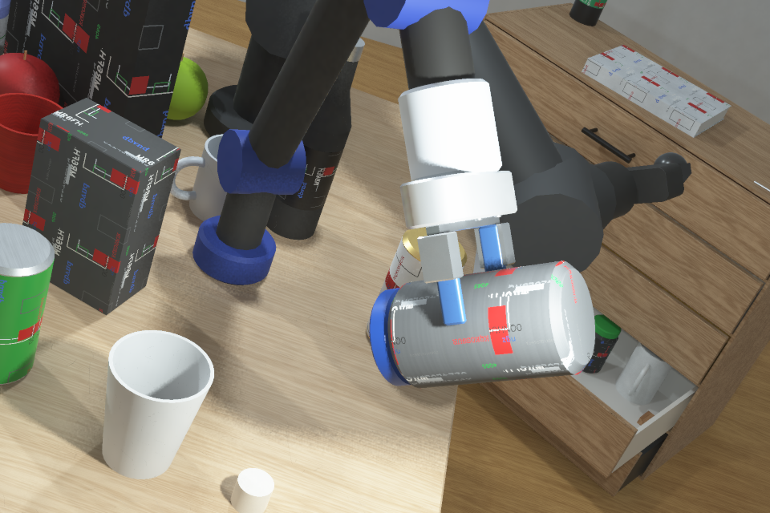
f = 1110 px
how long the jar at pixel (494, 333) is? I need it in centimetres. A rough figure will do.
15 cm.
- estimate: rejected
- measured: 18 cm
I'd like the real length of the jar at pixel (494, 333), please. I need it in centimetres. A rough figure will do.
18 cm.
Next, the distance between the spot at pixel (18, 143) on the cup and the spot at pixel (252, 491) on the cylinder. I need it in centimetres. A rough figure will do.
51 cm.
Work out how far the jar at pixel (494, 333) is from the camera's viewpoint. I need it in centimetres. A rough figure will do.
85 cm.
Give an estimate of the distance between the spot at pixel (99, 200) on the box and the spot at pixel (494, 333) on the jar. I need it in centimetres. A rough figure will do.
47 cm.
